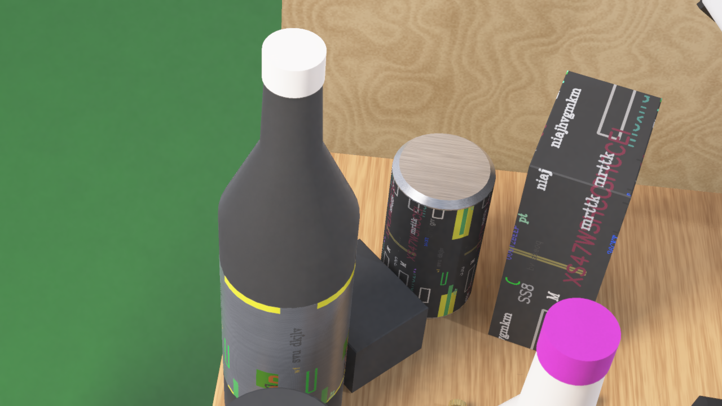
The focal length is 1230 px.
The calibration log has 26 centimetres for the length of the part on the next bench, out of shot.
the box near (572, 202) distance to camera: 72.2 centimetres
